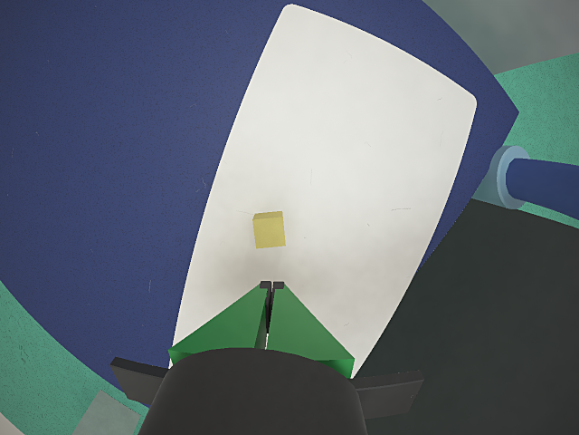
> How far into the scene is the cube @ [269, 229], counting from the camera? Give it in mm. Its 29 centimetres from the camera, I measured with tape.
290 mm
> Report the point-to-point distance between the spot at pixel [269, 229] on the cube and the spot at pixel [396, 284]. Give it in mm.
199 mm
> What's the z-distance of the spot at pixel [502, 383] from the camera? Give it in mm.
351 mm
